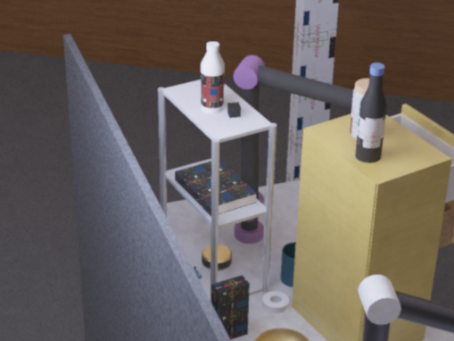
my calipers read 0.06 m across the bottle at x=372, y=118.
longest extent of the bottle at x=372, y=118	0.25 m.
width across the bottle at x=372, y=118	0.06 m.
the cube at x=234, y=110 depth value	2.86 m.
